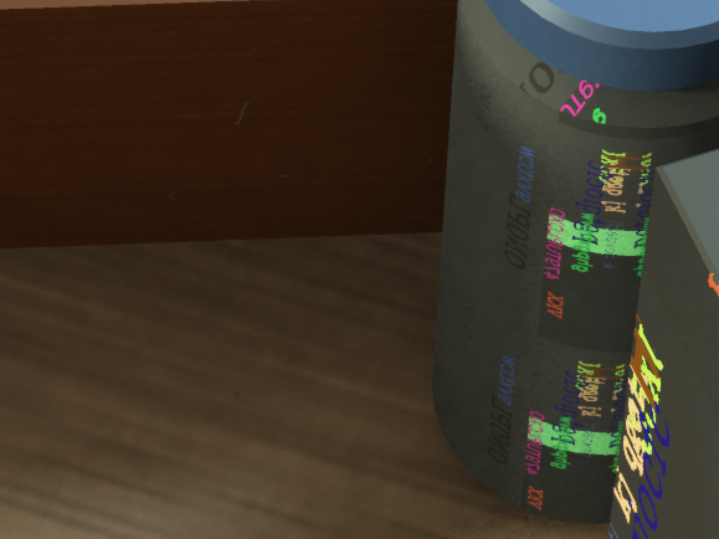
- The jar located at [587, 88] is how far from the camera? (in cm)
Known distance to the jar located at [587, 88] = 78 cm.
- 78 cm.
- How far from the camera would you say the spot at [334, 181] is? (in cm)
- Around 91 cm.
